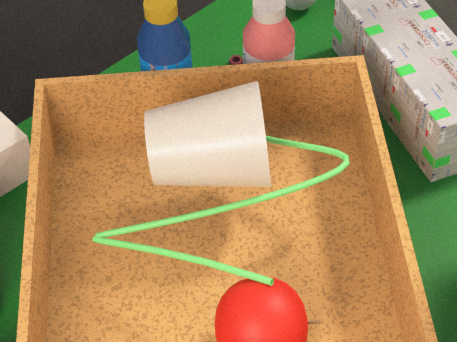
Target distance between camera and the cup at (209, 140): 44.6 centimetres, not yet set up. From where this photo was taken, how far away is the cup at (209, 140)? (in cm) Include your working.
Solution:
True size ≈ 9.6 cm
Edge pixels: (146, 148), (265, 133)
Apparent size = √((265 - 146)² + (148 - 133)²) = 120 px
Focal length ≈ 990 px
Distance from the camera = focal length · true size / apparent size = 990 · 9.6 / 120 = 79.2 cm
